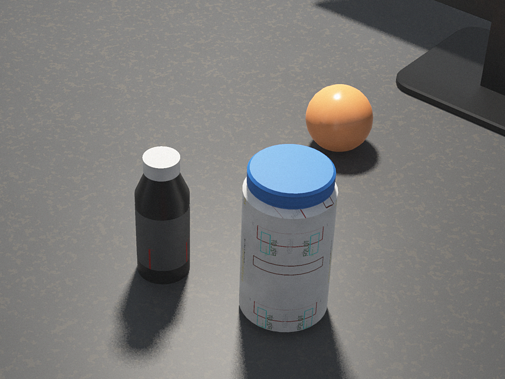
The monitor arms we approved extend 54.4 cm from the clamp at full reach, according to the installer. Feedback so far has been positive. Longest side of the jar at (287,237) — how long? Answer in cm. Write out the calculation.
Distance from the camera ≈ 88.5 cm
Opposite edges: (285, 332), (291, 144)
Span in pixels = √((291 - 285)² + (332 - 144)²) = 188 px
Focal length ≈ 1130 px
Real span = distance from the camera · span in pixels / focal length = 88.5 · 188 / 1130 = 14.7 cm
